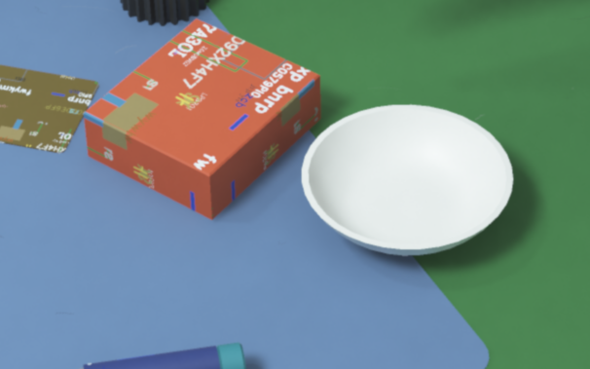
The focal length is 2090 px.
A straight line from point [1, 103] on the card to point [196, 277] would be 15.6 cm long.
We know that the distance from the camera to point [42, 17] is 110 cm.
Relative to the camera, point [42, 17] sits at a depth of 110 cm.
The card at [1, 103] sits 104.9 cm from the camera.
